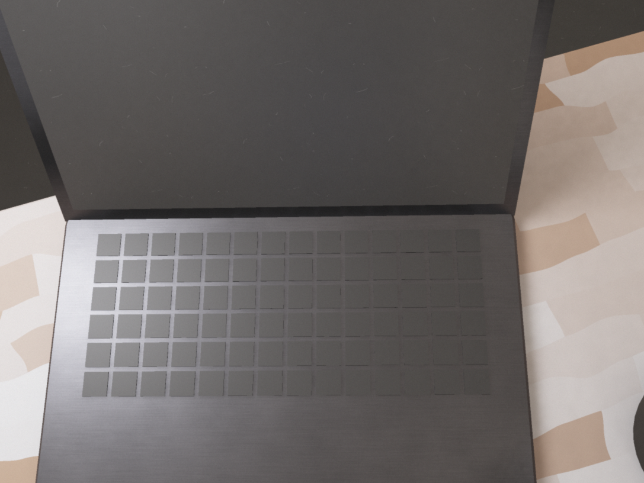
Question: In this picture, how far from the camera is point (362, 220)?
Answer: 0.486 metres

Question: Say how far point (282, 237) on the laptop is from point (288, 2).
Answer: 0.162 metres

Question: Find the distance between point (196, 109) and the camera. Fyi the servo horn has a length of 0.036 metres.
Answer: 0.433 metres

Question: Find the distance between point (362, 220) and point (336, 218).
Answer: 0.018 metres

